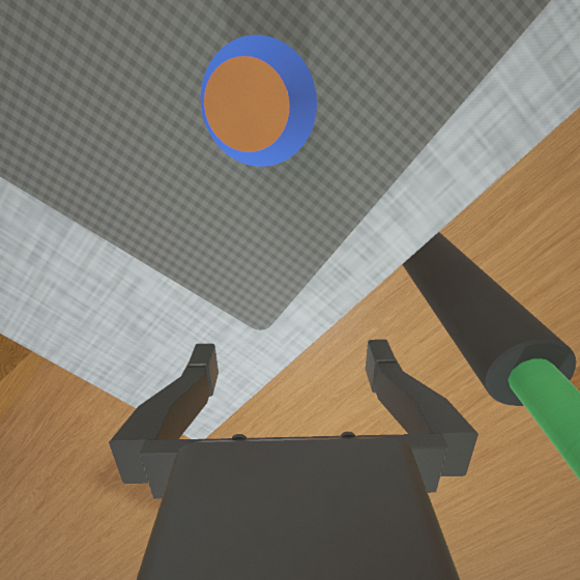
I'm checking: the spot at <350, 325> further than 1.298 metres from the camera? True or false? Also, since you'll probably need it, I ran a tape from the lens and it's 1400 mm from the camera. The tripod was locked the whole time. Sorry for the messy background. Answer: true
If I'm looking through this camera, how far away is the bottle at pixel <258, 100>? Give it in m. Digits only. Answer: 0.139
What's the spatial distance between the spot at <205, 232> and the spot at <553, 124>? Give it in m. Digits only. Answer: 0.33
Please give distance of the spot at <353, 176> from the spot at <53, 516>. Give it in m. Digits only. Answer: 2.609
